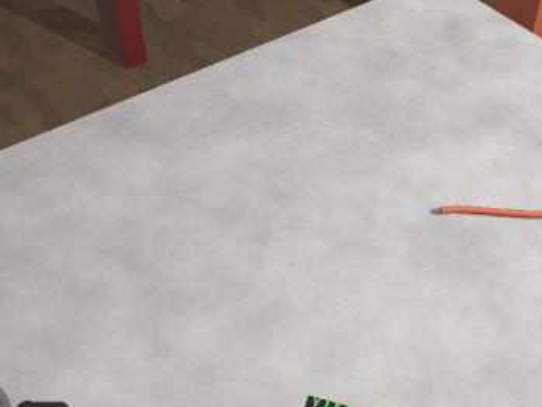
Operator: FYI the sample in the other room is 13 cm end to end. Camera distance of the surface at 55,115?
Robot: 203 cm
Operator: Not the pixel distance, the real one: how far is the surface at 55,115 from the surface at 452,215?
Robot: 160 cm
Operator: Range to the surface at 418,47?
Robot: 76 cm
